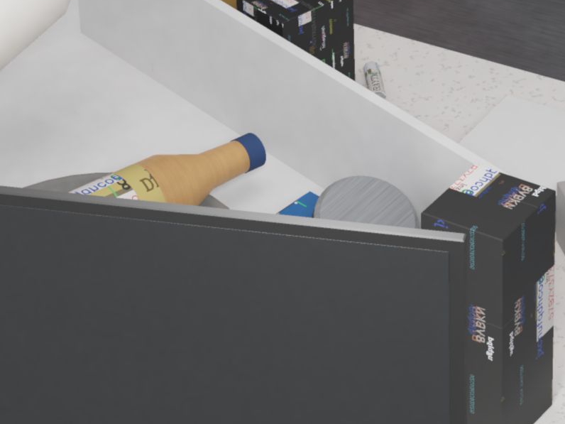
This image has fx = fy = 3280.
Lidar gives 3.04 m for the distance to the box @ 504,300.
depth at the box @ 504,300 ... 3.04 m
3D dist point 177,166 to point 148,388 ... 0.88 m
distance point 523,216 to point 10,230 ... 0.68 m
